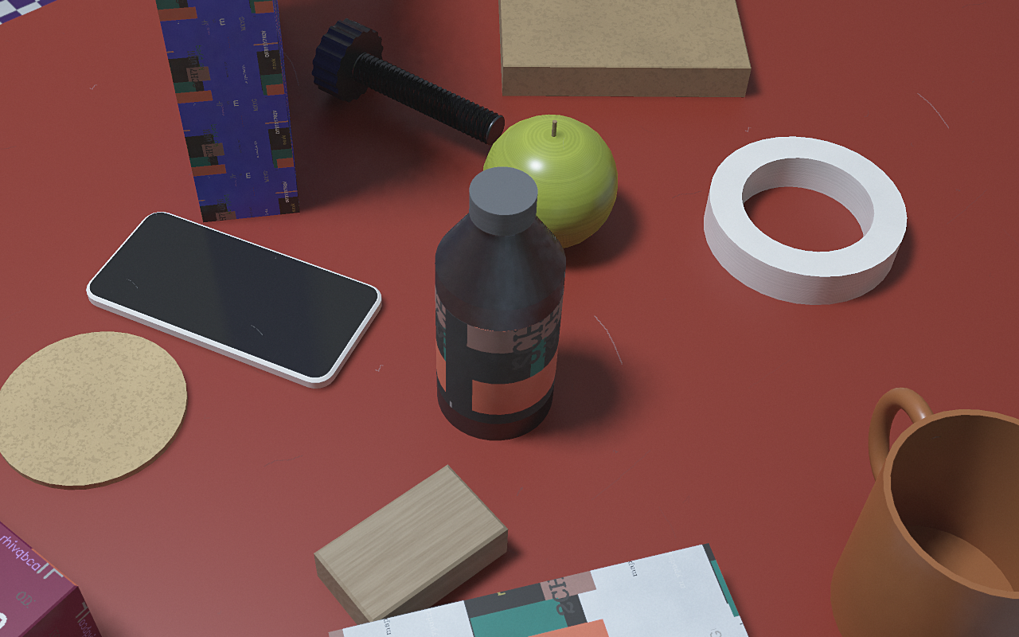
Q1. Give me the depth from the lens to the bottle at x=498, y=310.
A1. 579 mm

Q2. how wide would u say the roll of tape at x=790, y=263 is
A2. 110 mm

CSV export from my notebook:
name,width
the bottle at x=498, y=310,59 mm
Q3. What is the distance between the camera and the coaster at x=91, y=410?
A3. 658 mm

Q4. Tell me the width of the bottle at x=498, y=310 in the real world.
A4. 59 mm

